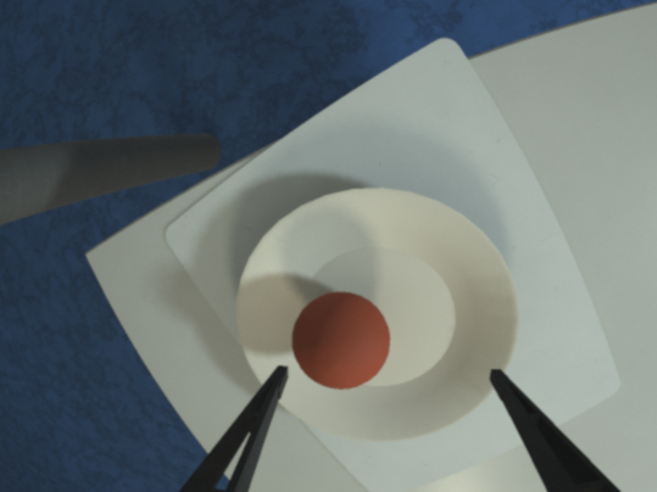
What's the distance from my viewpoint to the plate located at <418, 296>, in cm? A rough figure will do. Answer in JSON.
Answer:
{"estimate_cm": 28}
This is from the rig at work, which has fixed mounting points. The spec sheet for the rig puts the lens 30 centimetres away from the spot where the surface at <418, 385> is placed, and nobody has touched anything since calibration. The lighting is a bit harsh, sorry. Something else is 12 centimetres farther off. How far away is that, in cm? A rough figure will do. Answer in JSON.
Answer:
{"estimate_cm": 42}
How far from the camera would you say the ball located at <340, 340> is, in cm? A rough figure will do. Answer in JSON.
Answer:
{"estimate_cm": 23}
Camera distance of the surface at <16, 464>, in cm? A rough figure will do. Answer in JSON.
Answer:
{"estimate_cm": 166}
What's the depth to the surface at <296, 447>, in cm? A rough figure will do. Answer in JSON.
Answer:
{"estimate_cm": 35}
